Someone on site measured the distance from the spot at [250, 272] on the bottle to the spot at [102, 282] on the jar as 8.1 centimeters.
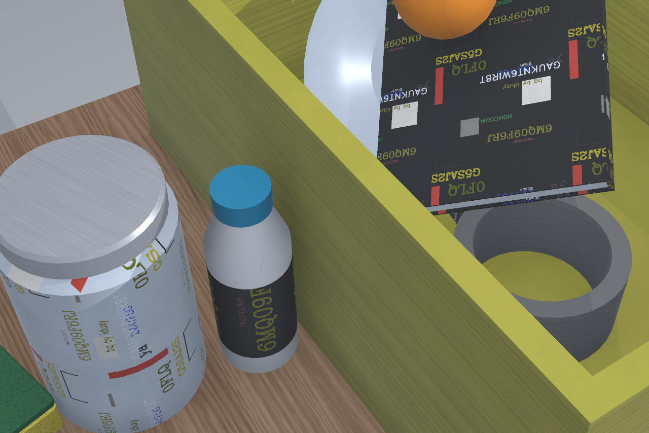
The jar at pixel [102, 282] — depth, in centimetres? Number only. 44.2
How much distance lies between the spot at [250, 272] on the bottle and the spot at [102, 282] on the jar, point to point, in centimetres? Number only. 8.1
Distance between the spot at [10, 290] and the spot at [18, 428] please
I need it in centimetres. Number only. 9
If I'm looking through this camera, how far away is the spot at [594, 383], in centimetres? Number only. 35.1
